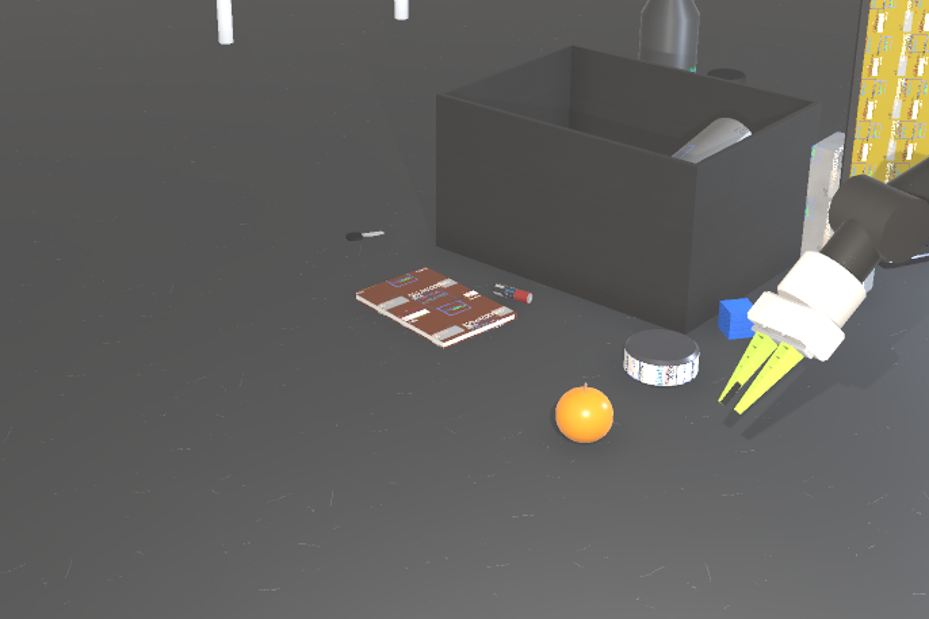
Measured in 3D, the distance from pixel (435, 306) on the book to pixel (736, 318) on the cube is 0.37m.
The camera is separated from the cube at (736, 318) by 1.82m.
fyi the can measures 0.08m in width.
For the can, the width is 0.08m.
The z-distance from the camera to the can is 1.67m.
